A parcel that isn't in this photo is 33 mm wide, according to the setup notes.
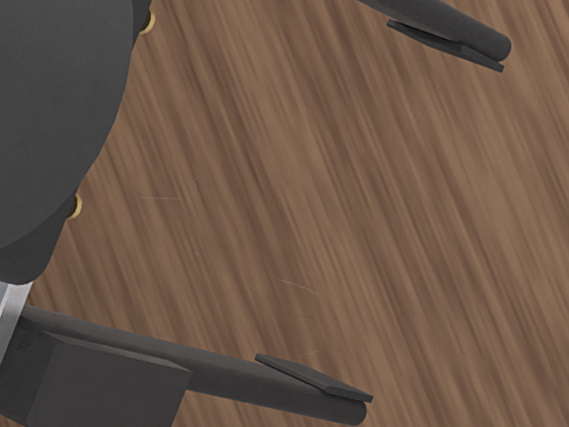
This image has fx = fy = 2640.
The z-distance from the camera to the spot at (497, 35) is 549 mm.
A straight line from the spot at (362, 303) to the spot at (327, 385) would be 883 mm long.
